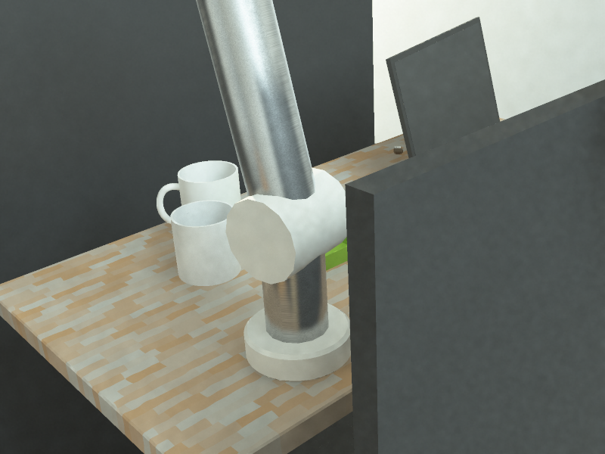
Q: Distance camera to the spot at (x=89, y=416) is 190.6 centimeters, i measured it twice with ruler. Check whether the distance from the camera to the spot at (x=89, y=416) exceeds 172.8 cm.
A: Yes.
